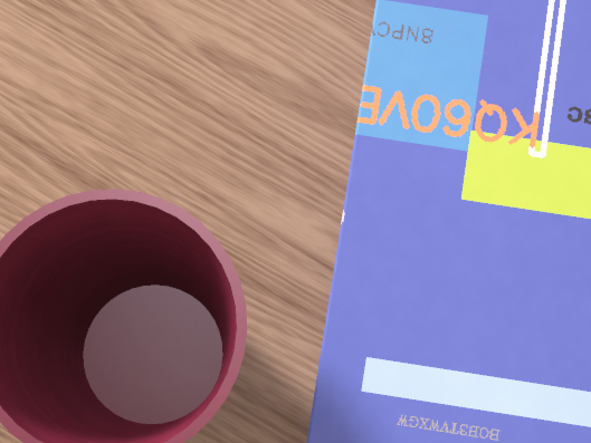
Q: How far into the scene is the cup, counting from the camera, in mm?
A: Around 432 mm.
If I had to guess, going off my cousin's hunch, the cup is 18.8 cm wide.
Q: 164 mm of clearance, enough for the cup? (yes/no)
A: Yes.
